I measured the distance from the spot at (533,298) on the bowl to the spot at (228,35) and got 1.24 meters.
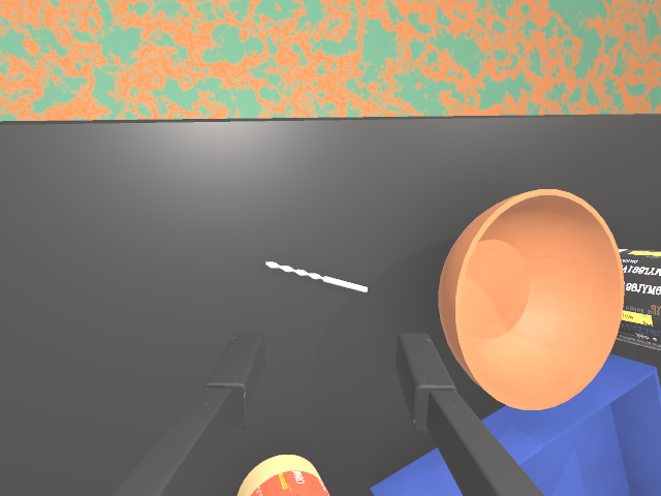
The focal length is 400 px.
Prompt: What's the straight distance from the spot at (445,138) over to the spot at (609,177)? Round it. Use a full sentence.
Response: The segment joining the spot at (445,138) and the spot at (609,177) has a length of 0.16 meters.

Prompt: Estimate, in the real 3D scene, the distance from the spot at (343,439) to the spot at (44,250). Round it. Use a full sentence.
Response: Taking depth into account, the spot at (343,439) and the spot at (44,250) are 0.2 meters apart.

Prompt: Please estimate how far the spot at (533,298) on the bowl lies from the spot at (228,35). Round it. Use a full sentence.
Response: The Euclidean distance from the spot at (533,298) on the bowl to the spot at (228,35) measures 1.24 meters.

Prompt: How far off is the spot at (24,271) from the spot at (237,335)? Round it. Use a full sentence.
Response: The distance from the spot at (237,335) to the spot at (24,271) is 0.12 meters.

